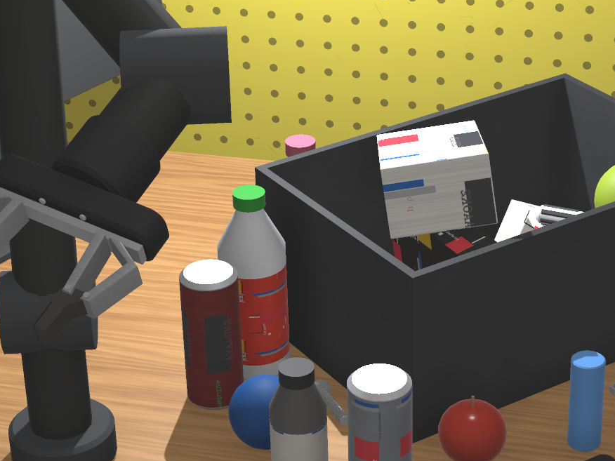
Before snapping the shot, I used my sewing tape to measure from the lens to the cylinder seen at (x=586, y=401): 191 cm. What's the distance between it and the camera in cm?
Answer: 191 cm
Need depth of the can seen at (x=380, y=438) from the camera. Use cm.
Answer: about 178 cm
